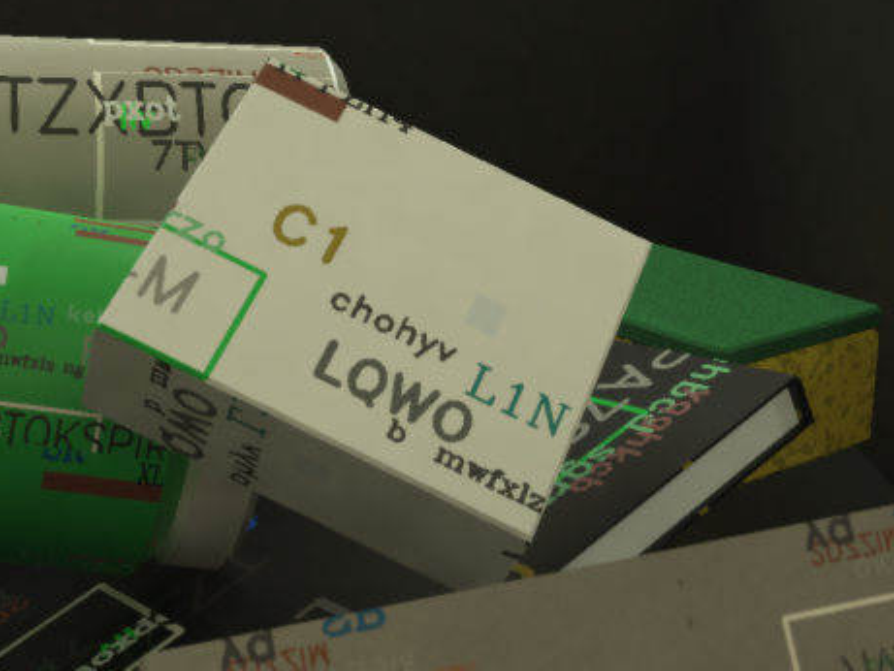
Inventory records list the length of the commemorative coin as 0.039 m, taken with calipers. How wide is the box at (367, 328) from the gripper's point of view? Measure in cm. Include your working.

Distance from the camera ~ 31.8 cm
Edges: (162, 224), (576, 428)
Size in pixels = sqrt((576 - 162)**2 + (428 - 224)**2) = 462 px
Focal length ~ 1770 px
Physical size = distance from the camera * size in pixels / focal length = 31.8 * 462 / 1770 = 8.3 cm
